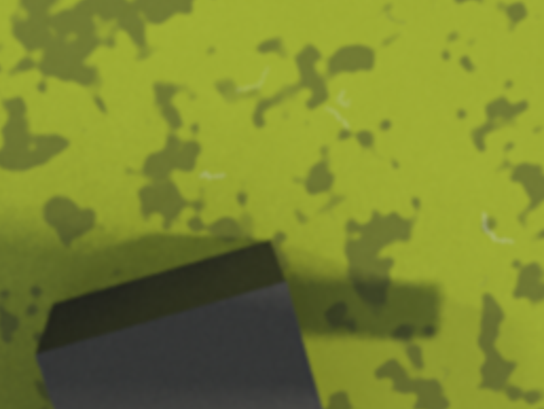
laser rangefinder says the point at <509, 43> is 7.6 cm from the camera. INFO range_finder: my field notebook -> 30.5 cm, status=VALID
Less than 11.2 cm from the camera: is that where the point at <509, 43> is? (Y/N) Y
